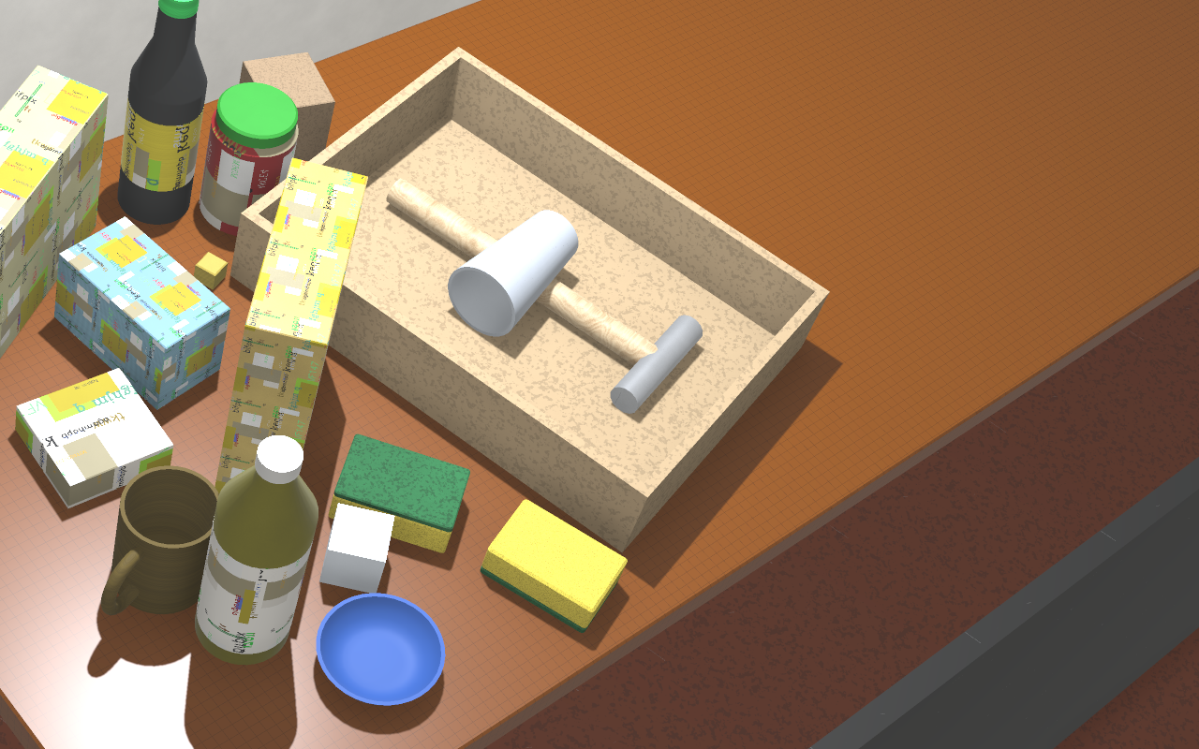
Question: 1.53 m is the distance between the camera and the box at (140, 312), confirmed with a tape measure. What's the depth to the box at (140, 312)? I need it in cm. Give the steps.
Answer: Depth = 153.0 cm (given)
No estimate is needed, so the answer is 153.0 cm.
